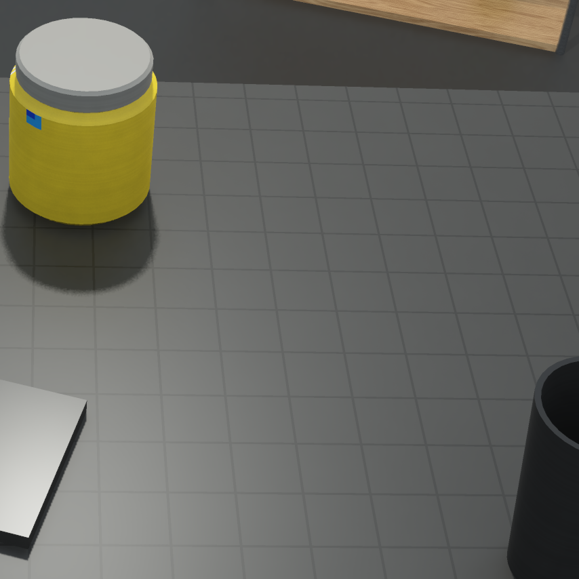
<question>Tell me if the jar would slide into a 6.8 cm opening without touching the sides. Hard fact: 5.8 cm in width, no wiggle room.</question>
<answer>Yes</answer>
